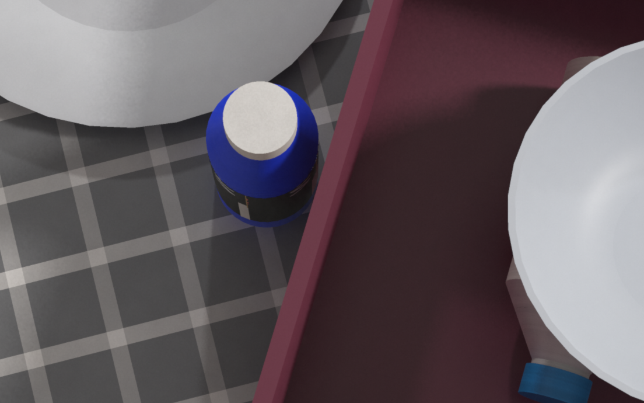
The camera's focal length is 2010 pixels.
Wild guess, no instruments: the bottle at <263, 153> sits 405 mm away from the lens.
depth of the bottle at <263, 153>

around 808 mm

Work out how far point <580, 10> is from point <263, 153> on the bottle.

around 210 mm

